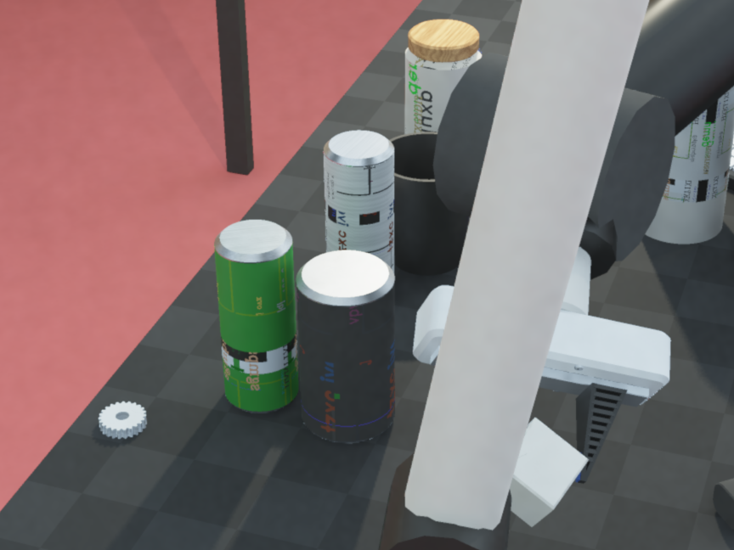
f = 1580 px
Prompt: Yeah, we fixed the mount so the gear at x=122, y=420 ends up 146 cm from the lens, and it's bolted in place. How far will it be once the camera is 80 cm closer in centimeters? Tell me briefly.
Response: Going by the figure you gave, it's 66 cm.

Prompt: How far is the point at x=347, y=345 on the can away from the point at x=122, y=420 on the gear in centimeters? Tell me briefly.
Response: It comes to 23.4 cm.

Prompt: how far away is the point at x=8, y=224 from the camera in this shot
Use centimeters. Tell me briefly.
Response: 420.4 cm.

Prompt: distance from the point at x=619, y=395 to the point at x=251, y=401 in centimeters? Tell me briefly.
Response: Straight line: 40.5 cm.

